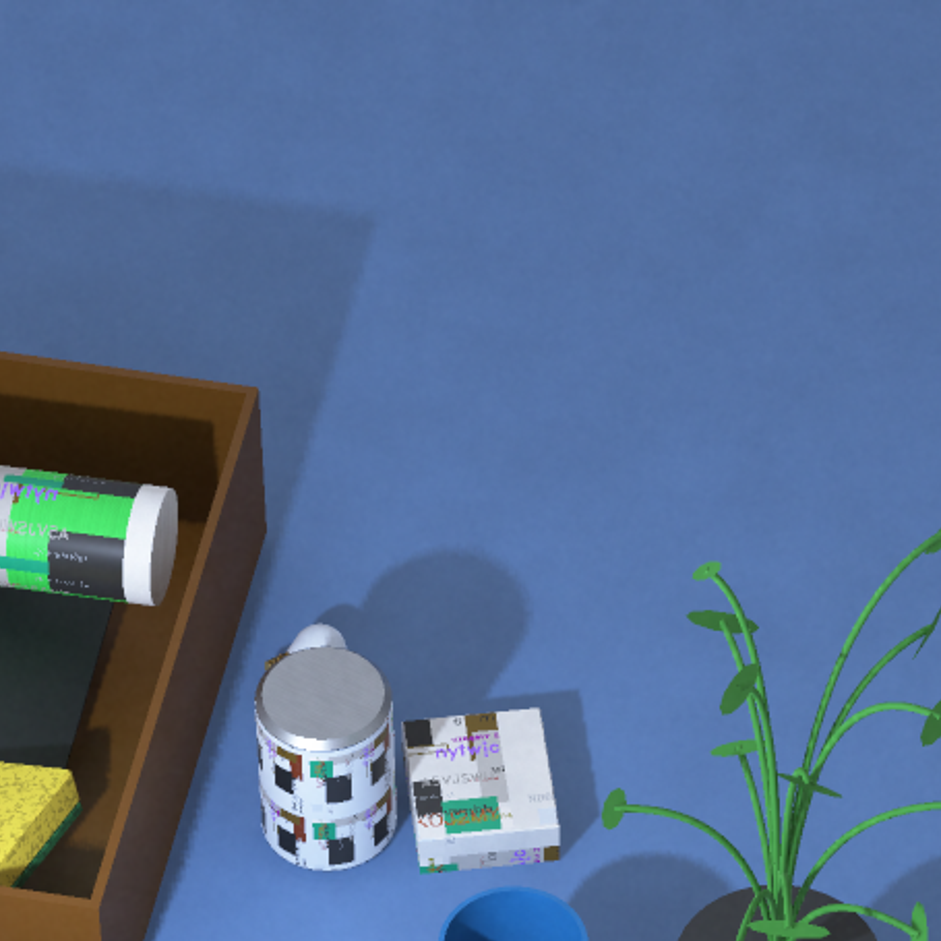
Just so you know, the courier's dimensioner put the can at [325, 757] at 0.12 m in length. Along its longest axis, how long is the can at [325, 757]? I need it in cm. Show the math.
Real size ≈ 12.0 cm (from the question)
No estimate is needed, so the answer is 12.0 cm.
